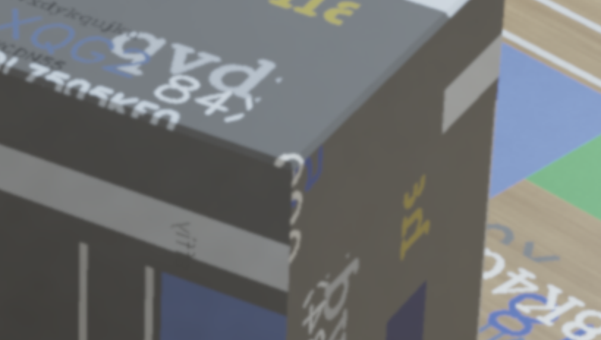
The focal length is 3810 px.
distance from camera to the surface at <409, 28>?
The depth is 0.536 metres.
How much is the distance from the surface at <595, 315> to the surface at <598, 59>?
I get 0.077 metres.
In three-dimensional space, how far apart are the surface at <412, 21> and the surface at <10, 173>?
About 0.06 metres apart.
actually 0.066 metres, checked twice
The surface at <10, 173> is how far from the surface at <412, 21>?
According to the information above, 0.066 metres.
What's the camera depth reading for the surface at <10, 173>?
0.582 metres from the camera.
